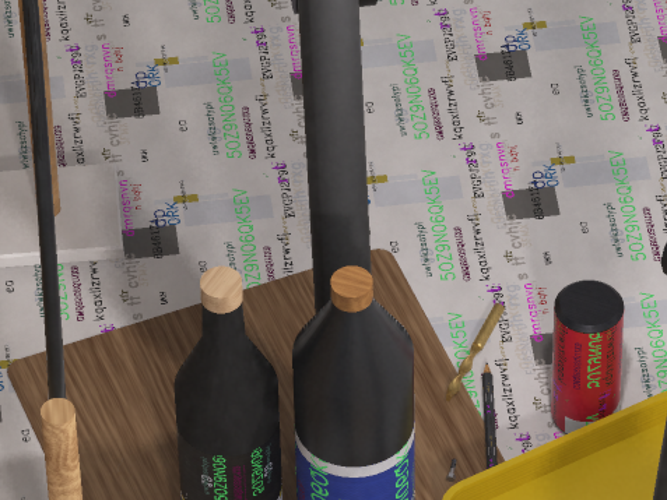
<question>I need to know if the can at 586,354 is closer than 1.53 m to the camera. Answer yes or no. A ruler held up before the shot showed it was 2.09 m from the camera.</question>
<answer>no</answer>
